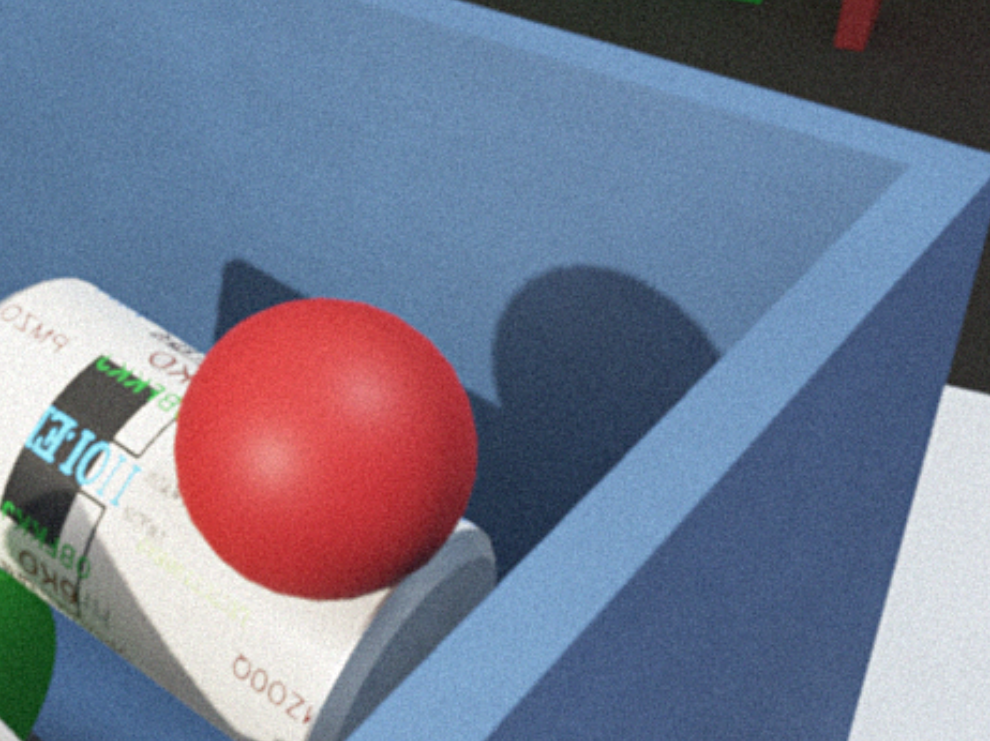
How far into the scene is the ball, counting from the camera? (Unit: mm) About 308mm
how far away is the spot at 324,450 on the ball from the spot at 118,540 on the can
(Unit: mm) About 78mm
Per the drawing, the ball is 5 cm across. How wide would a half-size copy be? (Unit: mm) 25mm
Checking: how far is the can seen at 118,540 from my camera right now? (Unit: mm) About 341mm
